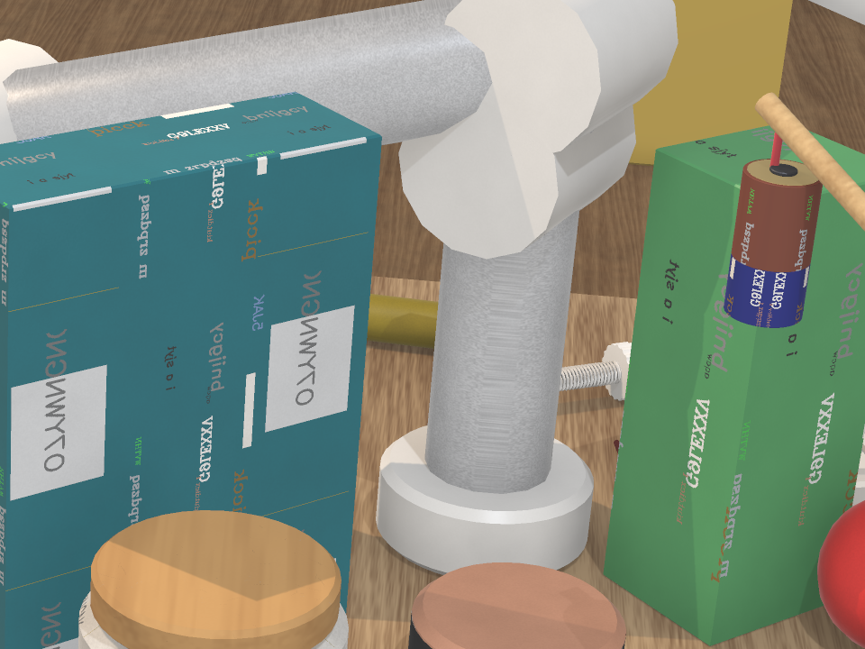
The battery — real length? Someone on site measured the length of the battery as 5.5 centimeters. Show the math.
Physical size = 5.5 cm (your figure)
There's nothing to calculate: the length is 5.5 cm.
